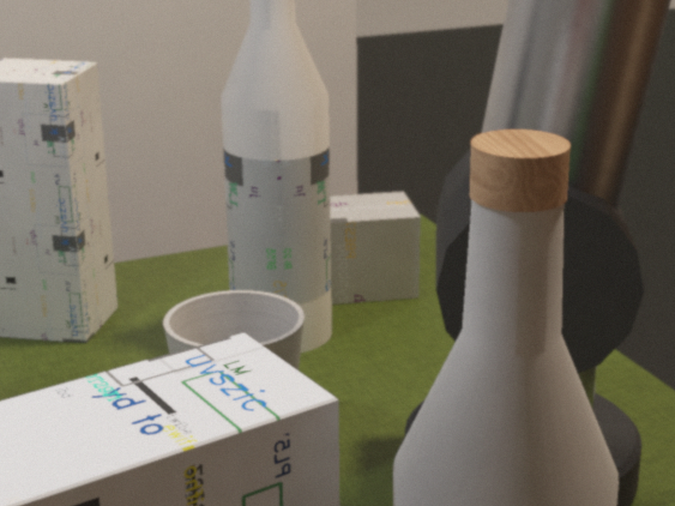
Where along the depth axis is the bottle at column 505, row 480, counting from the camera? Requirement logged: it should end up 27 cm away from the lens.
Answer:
About 38.4 cm from the camera.
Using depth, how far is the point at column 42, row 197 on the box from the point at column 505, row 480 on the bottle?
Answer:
Straight line: 59.2 cm.
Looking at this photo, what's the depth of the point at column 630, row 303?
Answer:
Approximately 64.7 cm.
